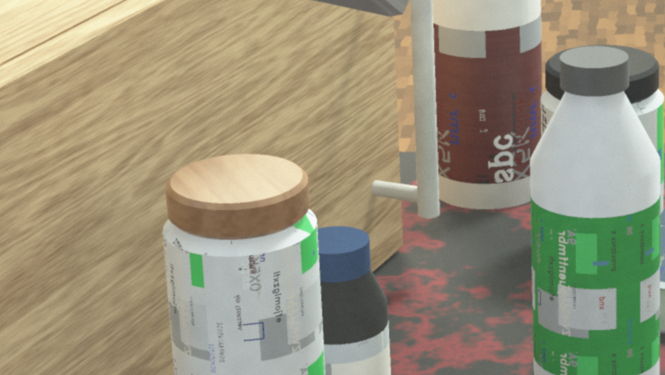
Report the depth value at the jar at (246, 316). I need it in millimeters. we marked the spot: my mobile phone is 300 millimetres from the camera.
Depth: 853 millimetres.

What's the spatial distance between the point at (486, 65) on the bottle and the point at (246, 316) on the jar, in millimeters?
I'd say 375 millimetres.

